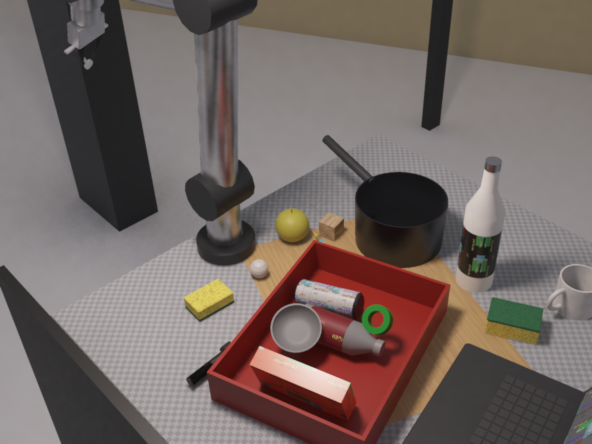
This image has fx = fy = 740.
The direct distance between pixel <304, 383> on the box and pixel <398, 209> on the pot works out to 61 cm.
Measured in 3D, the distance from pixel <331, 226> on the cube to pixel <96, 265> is 160 cm.
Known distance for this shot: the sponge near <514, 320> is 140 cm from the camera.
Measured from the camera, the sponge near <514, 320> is 140 cm away.
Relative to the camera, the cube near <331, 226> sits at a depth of 163 cm.
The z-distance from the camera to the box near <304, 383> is 124 cm.
